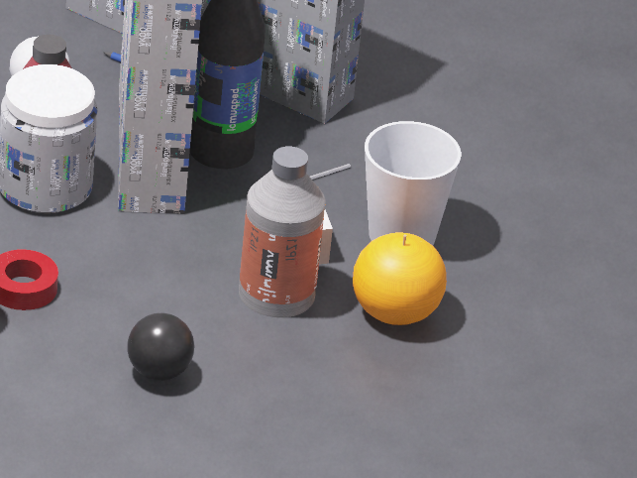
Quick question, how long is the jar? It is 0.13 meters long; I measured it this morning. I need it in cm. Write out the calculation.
Real span = 13.0 cm (from the question)
There's nothing to calculate: the length is 13.0 cm.
